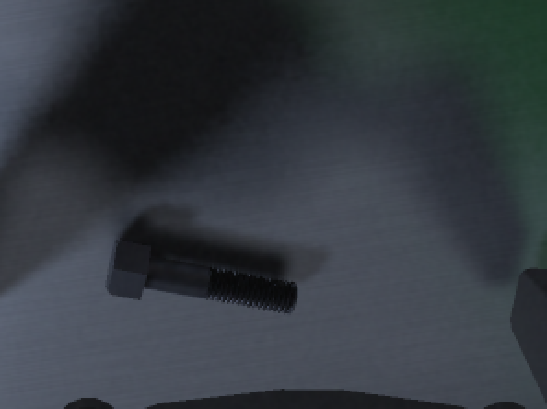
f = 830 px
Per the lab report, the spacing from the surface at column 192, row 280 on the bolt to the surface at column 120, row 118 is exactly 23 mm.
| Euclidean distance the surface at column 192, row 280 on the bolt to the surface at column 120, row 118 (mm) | 23 |
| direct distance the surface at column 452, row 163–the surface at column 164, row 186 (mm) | 37 |
